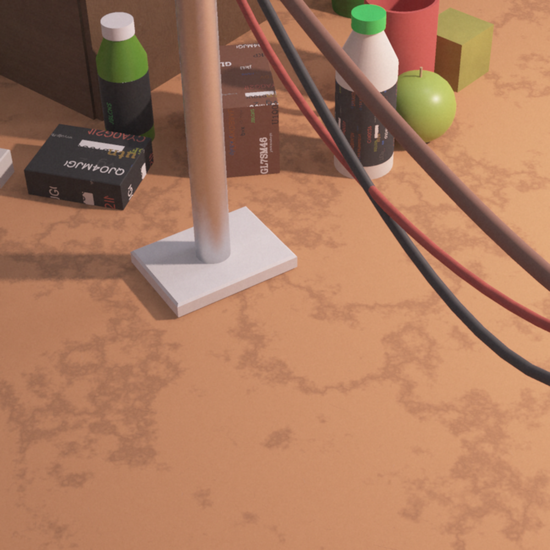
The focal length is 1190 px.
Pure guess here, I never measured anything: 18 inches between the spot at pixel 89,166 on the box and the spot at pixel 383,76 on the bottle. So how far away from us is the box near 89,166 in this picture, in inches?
42.5
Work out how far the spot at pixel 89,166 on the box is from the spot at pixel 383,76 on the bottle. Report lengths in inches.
10.9
